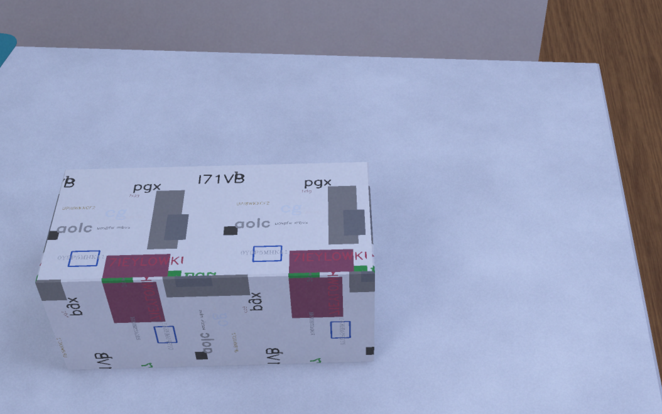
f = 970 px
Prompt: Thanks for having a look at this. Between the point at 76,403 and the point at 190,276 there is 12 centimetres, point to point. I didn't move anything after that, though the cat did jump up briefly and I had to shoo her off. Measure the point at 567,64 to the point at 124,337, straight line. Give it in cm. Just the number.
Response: 44.7

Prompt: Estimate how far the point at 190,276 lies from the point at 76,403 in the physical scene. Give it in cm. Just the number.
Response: 12

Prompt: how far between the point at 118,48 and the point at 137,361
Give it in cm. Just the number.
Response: 81.5

